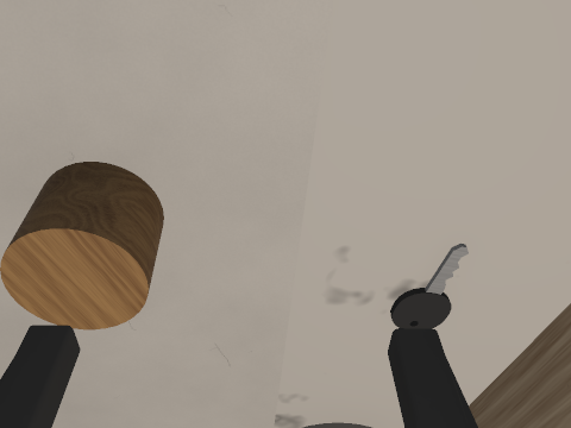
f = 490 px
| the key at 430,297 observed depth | 22.6 centimetres. |
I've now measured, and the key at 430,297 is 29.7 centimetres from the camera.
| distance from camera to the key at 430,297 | 29.7 centimetres. |
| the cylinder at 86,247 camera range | 19.7 centimetres. |
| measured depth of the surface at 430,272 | 29 centimetres. |
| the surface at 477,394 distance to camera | 37.2 centimetres. |
